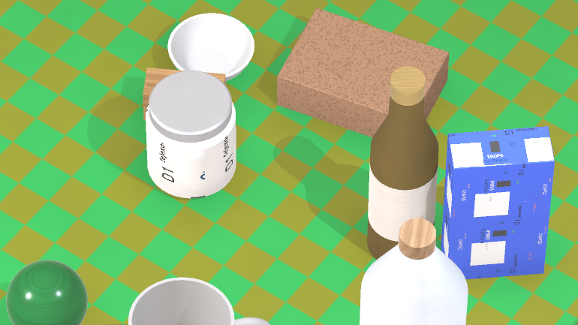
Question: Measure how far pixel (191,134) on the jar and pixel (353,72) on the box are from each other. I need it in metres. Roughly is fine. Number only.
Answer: 0.2

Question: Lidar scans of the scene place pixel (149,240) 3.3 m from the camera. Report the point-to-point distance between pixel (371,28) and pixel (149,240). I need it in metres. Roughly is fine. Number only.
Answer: 0.3

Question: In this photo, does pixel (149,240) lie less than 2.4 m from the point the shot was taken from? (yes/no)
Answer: no

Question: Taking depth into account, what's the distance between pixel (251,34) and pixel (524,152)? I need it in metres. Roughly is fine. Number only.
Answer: 0.4

